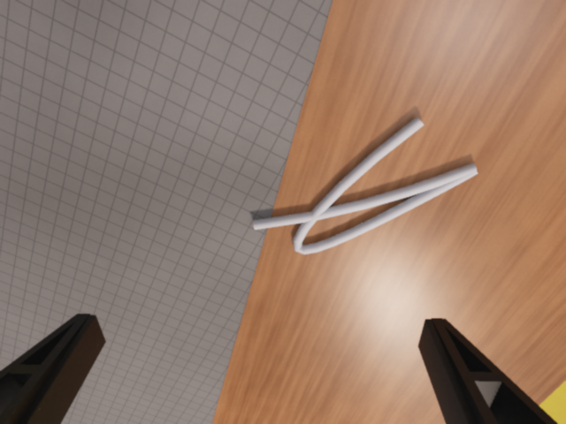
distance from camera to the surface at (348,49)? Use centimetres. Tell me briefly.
17.4 cm.
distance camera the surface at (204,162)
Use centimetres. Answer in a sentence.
It's about 20.8 cm away.
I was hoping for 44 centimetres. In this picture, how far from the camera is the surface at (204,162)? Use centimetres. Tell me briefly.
20.8 cm or so.
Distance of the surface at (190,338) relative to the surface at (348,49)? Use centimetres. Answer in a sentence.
I'd say 23.5 cm.
